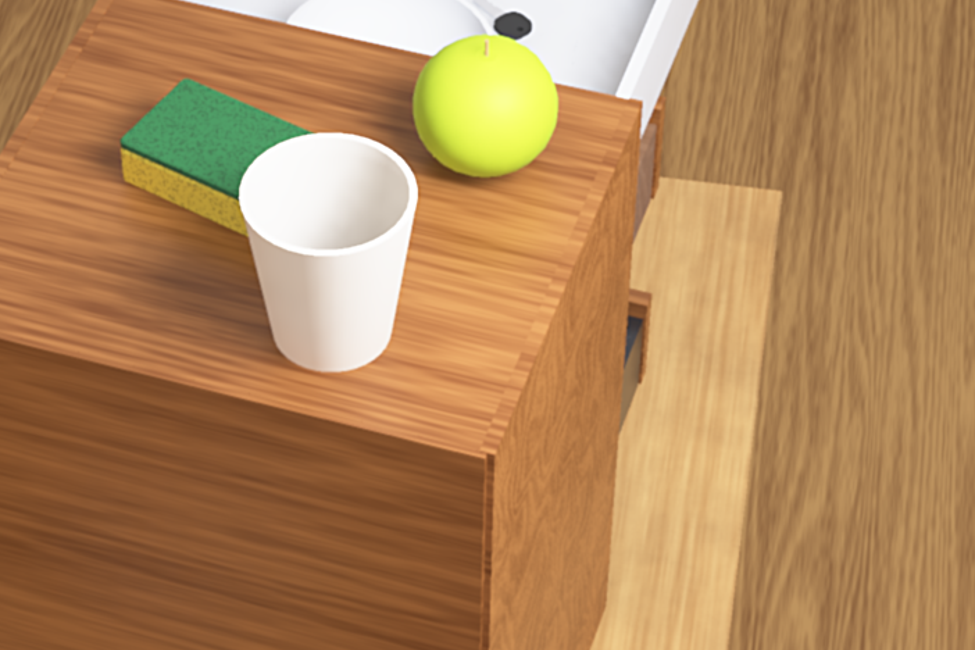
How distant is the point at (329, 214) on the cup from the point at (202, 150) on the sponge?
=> Estimated: 0.1 metres.
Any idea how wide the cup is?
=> Looks like 0.08 metres.
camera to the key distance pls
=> 1.89 metres or so.
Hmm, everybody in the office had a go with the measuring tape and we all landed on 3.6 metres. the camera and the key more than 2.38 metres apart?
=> Yes
